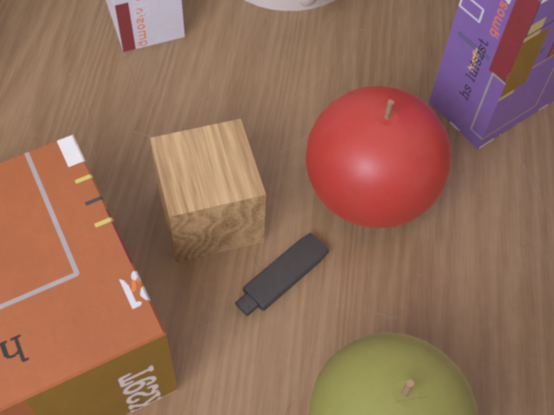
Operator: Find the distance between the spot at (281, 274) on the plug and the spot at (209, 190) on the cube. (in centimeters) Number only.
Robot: 5.2
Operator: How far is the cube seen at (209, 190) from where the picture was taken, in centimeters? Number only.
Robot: 32.9
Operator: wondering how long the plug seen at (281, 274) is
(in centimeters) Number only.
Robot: 4.8
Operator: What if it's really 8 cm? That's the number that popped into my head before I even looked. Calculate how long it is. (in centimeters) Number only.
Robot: 4.8
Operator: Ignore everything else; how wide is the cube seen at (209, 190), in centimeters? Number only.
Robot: 4.2
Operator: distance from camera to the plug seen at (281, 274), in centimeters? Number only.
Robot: 34.6
